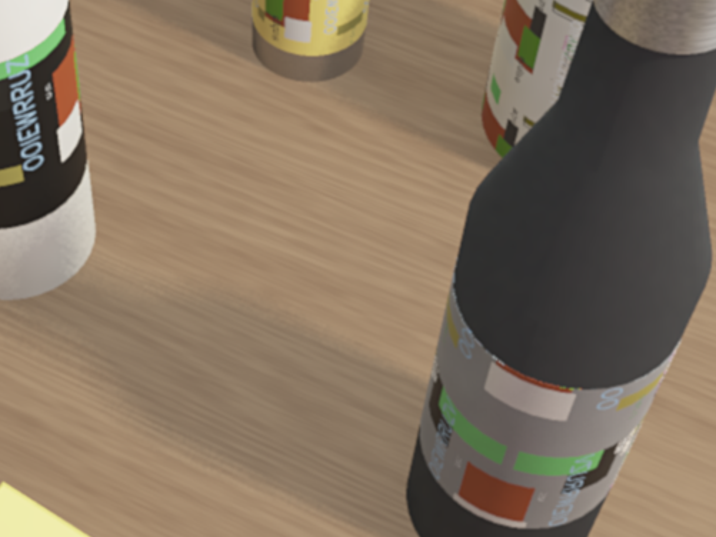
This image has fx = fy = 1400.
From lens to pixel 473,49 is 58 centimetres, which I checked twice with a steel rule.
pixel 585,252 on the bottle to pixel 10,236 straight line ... 21.9 centimetres
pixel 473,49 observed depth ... 58 centimetres
